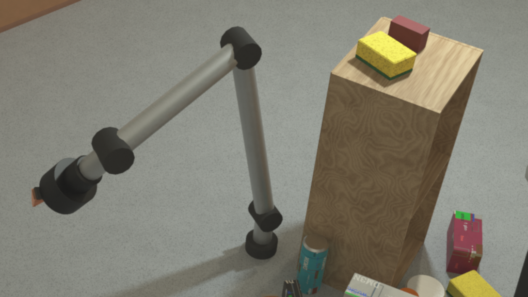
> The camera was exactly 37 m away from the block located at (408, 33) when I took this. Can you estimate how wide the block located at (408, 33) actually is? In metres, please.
0.05 m.
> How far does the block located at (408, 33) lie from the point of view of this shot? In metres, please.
37 m can't be right. It looks like about 1.55 m.
